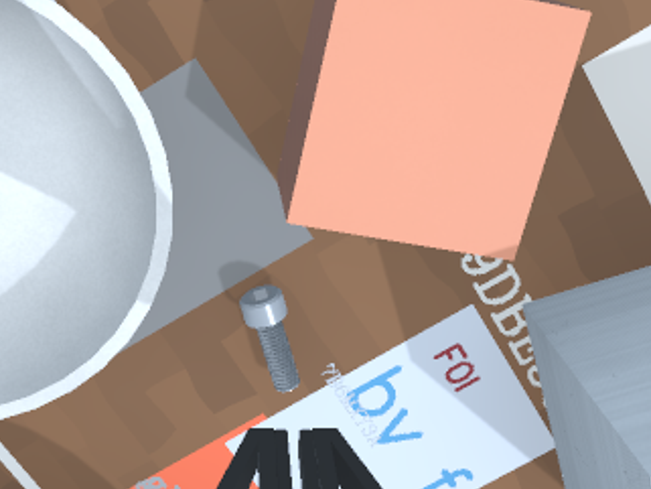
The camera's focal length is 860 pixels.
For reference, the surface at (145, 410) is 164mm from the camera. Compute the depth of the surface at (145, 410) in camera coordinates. 164mm.
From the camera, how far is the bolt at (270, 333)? 154mm.
